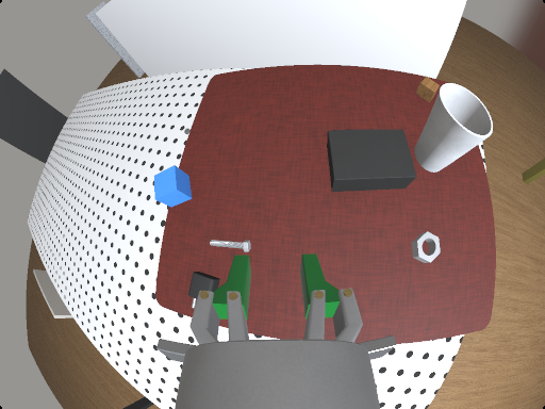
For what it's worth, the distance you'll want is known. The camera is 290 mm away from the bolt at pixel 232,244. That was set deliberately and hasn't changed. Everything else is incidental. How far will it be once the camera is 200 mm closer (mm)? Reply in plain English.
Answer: Going by the figure you gave, it's 90 mm.
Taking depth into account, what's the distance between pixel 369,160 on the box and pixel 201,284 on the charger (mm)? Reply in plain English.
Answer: 281 mm
